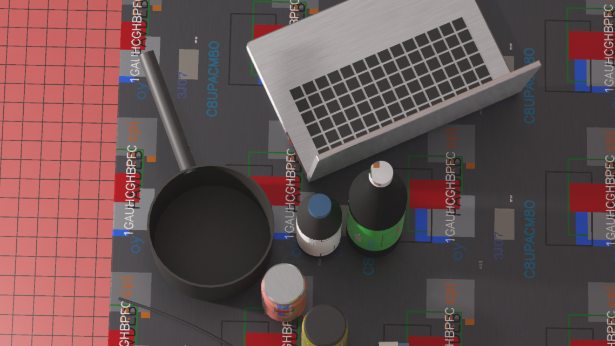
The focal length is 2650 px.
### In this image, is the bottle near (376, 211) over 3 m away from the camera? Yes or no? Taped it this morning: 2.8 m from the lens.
no

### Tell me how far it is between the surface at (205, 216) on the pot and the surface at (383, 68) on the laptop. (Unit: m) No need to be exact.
0.3 m

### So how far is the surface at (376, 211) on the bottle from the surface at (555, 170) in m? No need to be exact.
0.3 m

